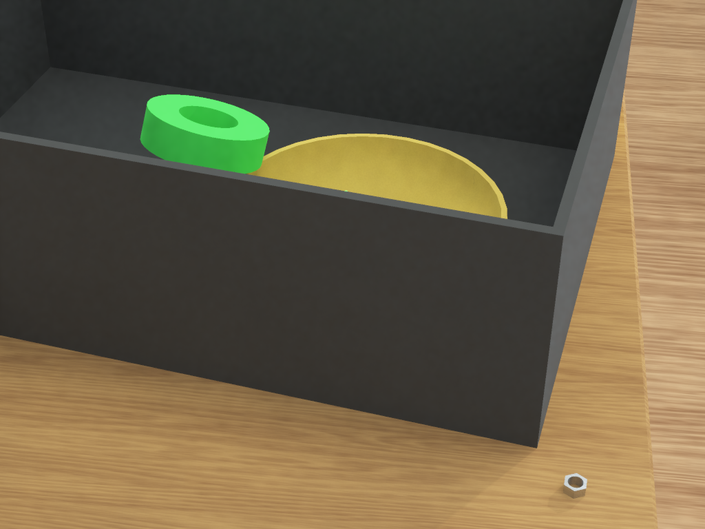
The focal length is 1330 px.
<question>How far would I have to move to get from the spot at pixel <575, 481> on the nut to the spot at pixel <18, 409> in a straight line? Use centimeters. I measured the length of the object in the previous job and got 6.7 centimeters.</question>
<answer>26.1 centimeters.</answer>
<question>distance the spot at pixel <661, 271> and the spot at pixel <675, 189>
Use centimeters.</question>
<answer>25.3 centimeters.</answer>
